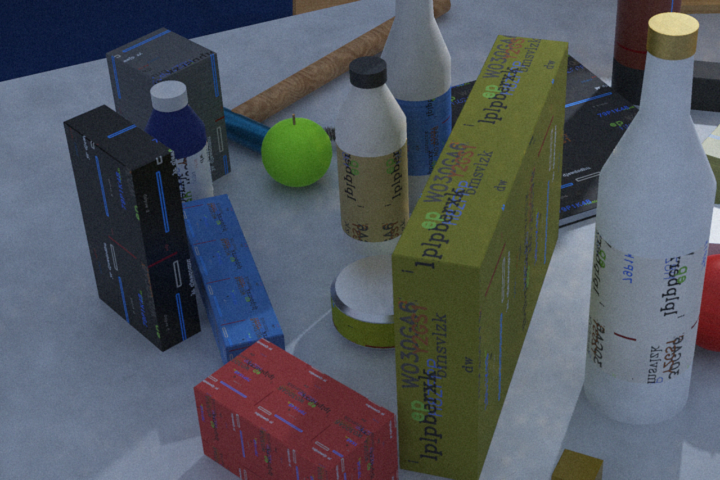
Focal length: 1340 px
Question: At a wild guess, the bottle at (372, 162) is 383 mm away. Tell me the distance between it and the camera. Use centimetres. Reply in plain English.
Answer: The camera is separated from the bottle at (372, 162) by 108.3cm.

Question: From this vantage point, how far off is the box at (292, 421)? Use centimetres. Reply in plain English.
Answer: The camera is separated from the box at (292, 421) by 88.8cm.

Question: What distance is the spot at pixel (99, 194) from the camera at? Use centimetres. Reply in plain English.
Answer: Relative to the camera, the spot at pixel (99, 194) sits at a depth of 101.4cm.

